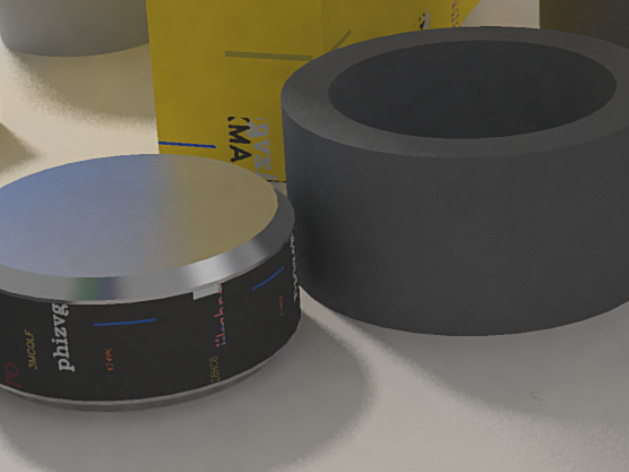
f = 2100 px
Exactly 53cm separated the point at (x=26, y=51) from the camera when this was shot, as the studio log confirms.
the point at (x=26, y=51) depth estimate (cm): 53
